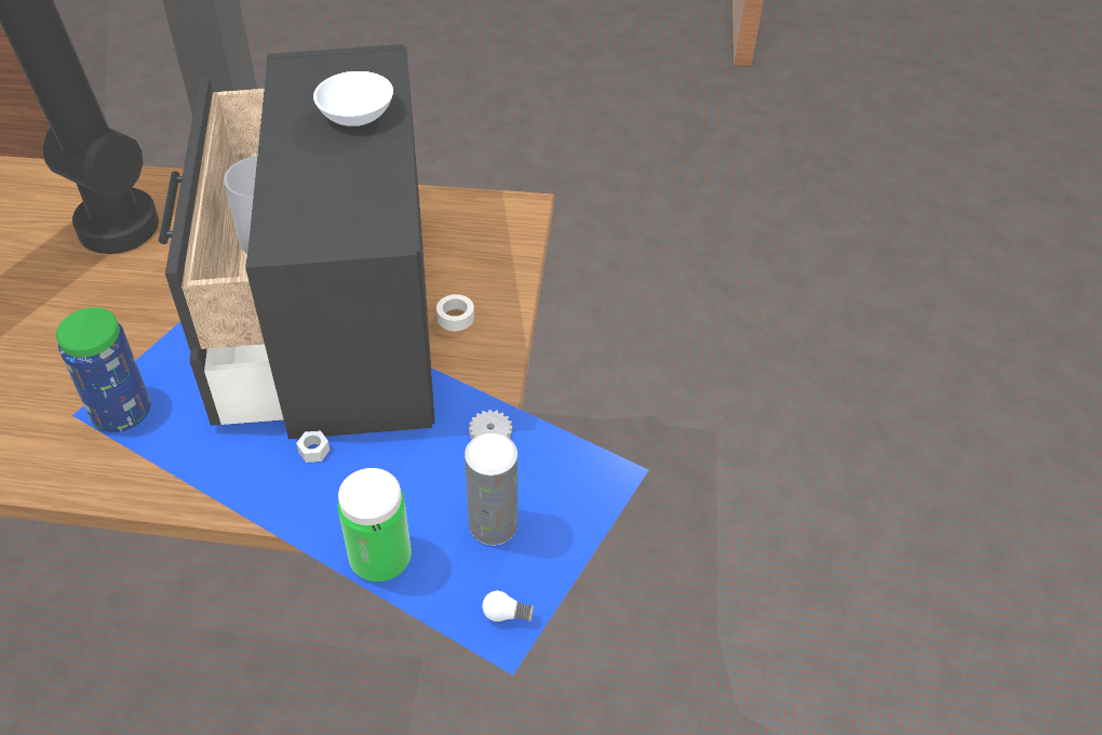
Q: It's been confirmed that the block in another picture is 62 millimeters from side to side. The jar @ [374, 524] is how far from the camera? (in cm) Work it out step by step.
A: Actual span ≈ 6.4 cm
Edges: (342, 528), (407, 520)
Apparent span = sqrt((407 - 342)^2 + (528 - 520)^2) = 65 px
Focal length ≈ 1060 px
Distance from the camera = focal length * actual span / apparent span = 1060 * 6.4 / 65 = 104.4 cm
